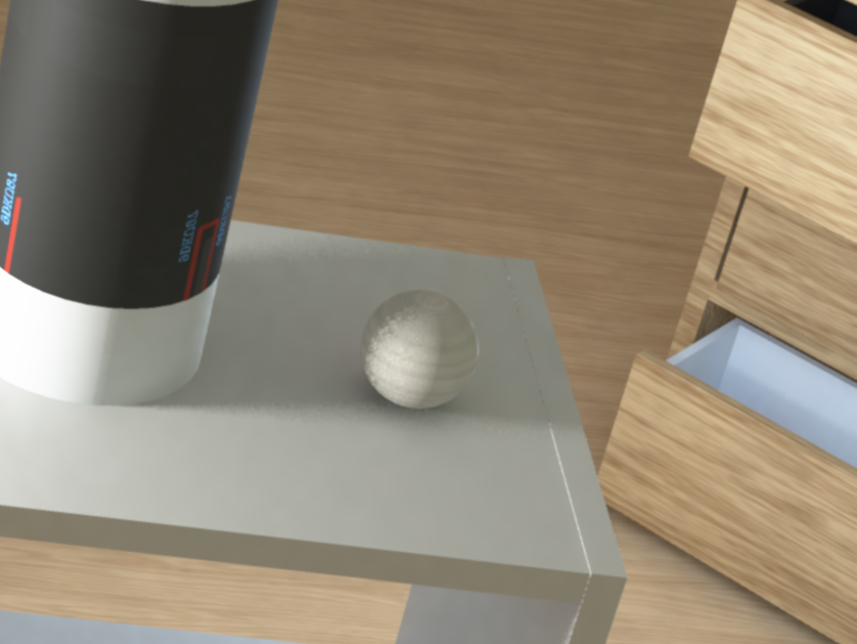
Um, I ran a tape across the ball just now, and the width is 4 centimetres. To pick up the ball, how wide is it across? 4 centimetres
